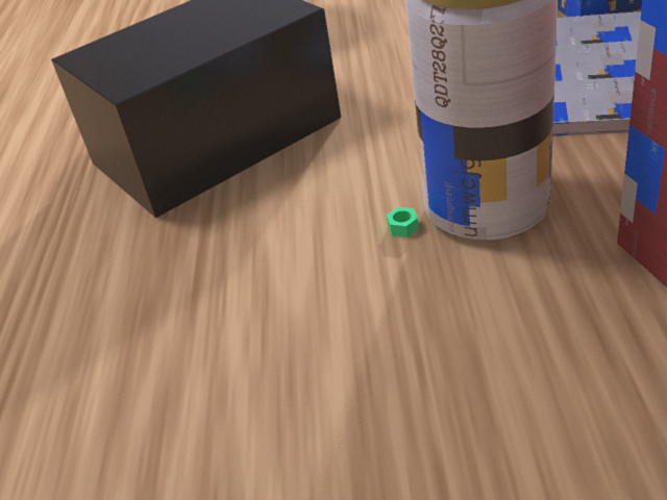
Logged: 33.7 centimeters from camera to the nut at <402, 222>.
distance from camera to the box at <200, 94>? 36.1 centimeters
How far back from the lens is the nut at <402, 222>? 33.7 centimeters
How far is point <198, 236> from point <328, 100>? 10.4 centimeters
